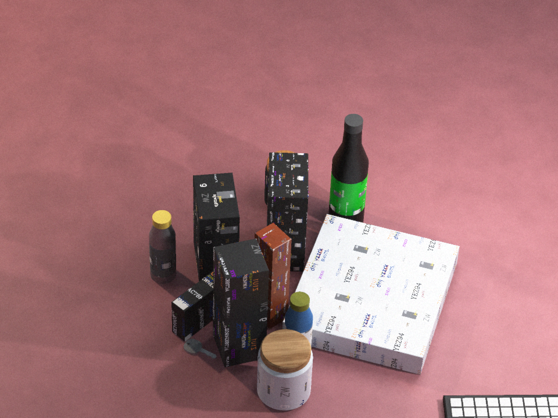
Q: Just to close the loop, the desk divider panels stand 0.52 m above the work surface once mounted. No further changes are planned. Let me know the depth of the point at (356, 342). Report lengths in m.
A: 2.81 m from the camera.
